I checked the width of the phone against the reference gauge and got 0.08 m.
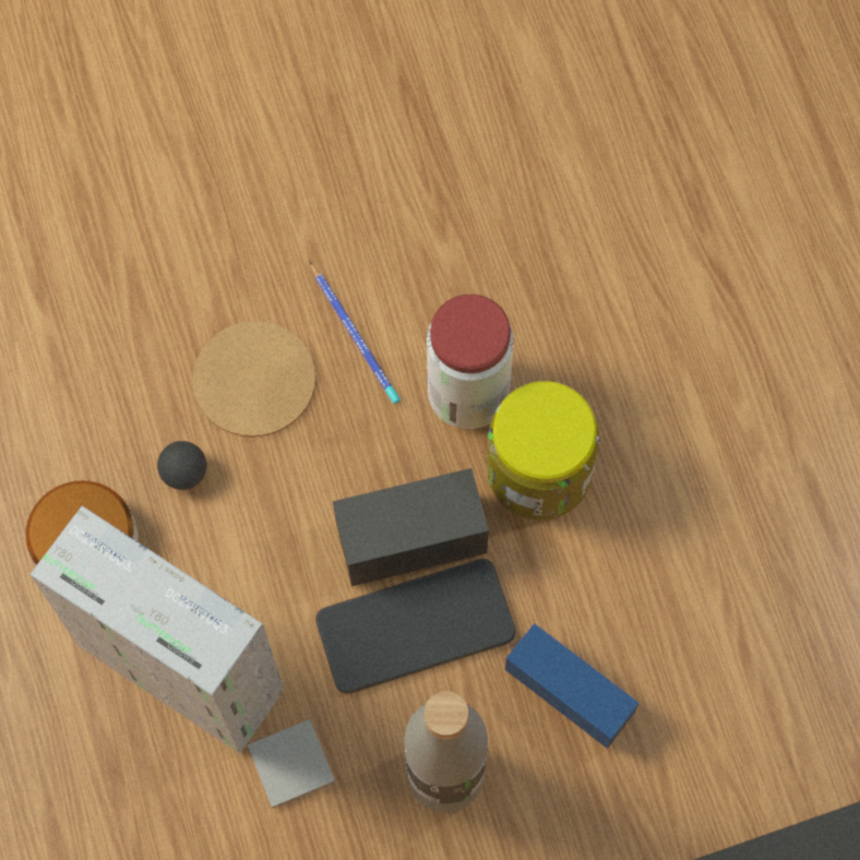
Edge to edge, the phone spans 0.08 m.
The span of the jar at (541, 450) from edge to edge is 0.09 m.
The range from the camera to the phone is 1.96 m.
